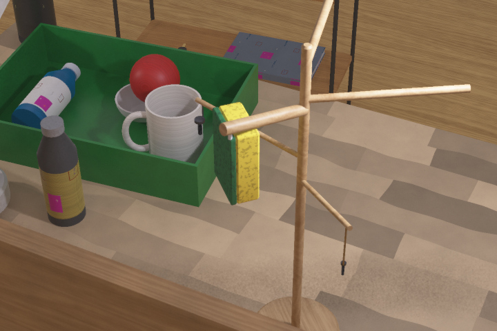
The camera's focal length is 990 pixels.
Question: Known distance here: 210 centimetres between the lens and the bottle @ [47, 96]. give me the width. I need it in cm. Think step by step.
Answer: Distance = 210.0 cm, as given
Endpoints: (36, 86), (62, 109)
Size in pixels = sqrt((62 - 36)^2 + (109 - 86)^2) = 35 px
True size = distance * size in pixels / focal length = 210.0 * 35 / 990 = 7.4 cm
